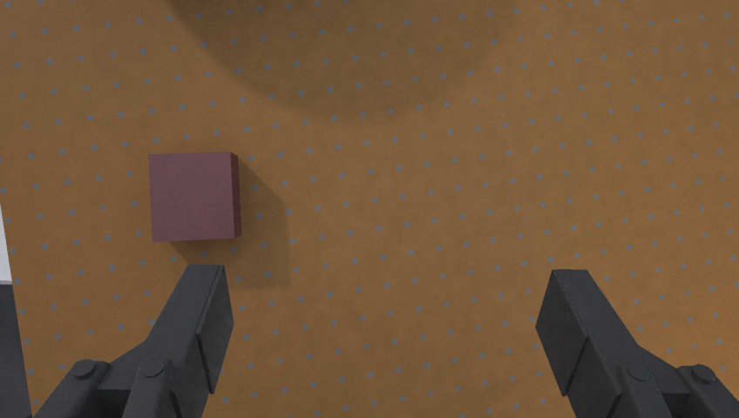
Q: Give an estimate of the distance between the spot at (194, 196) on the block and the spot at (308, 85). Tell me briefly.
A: roughly 7.1 centimetres
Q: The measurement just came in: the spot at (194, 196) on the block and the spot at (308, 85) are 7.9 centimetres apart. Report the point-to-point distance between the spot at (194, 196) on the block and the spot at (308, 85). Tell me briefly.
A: 7.9 centimetres, as you mentioned.
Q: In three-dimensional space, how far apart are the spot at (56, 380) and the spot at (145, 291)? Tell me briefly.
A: Straight line: 6 centimetres.
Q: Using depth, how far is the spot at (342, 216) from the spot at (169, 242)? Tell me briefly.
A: 8.7 centimetres
